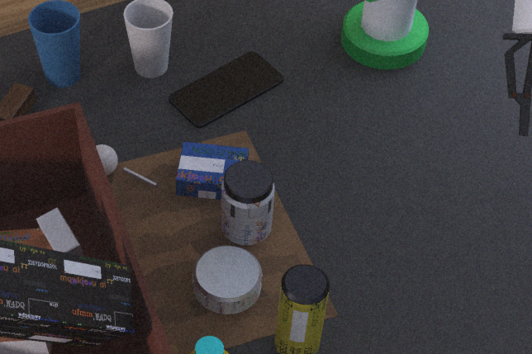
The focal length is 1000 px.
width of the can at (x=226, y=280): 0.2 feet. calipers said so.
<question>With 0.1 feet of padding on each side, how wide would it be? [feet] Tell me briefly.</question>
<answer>That comes to 0.4 feet.</answer>
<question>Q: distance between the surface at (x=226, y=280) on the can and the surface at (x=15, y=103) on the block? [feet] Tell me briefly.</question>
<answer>I get 1 foot.</answer>
